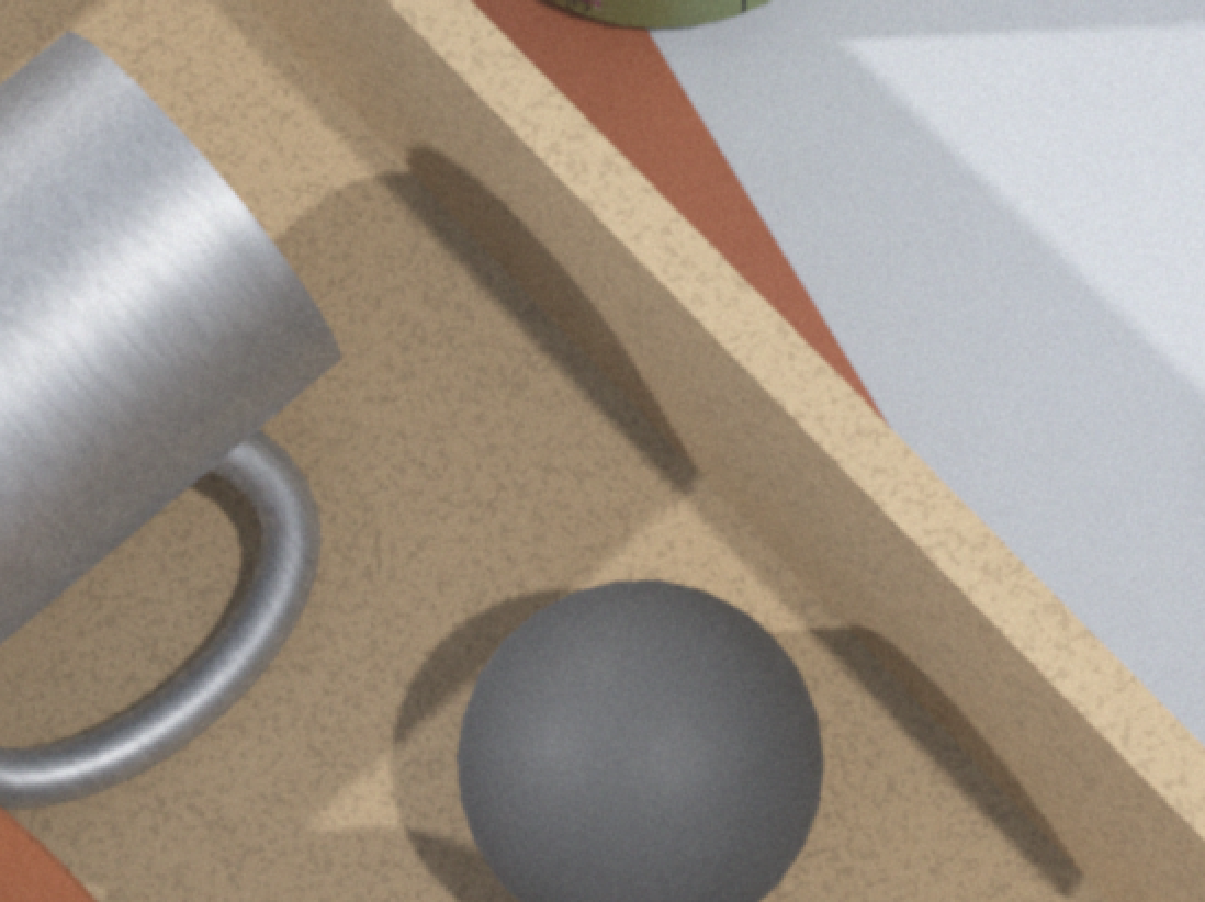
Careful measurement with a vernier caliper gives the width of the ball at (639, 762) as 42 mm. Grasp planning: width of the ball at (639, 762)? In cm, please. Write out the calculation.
Actual size ≈ 4.2 cm (given)
No estimate is needed, so the answer is 4.2 cm.
